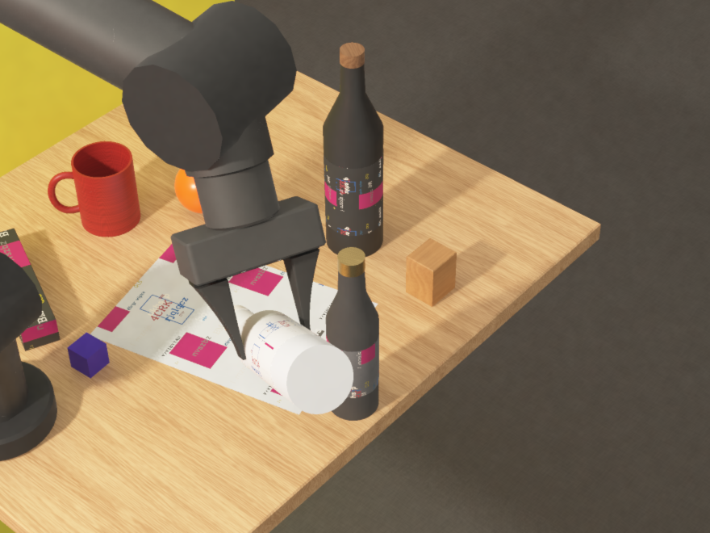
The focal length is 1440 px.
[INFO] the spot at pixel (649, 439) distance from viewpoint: 9.2 ft
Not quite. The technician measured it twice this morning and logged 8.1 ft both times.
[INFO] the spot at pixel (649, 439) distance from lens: 8.1 ft
